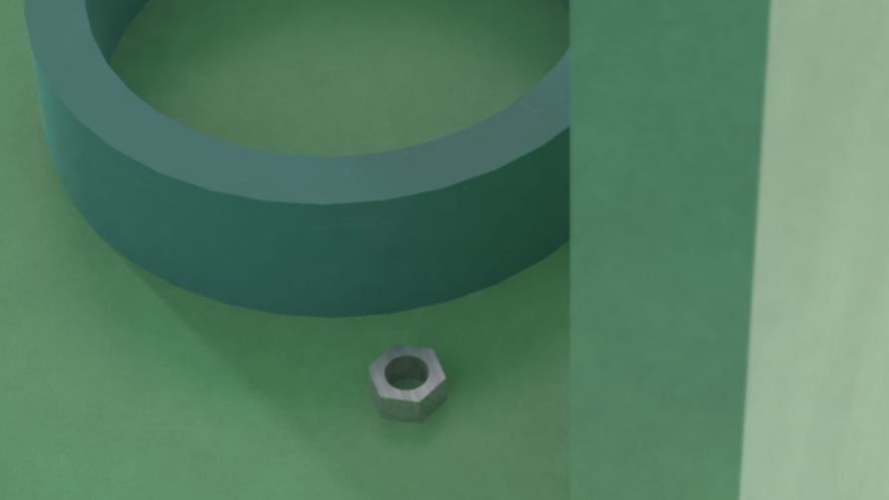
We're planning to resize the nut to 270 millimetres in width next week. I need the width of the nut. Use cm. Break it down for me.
Depth: about 42.1 cm
Endpoints: (368, 378), (445, 388)
Span in pixels = sqrt((445 - 368)^2 + (388 - 378)^2) = 78 px
Focal length: about 3040 px
Actual span = depth * span in pixels / focal length = 42.1 * 78 / 3040 = 1.1 cm
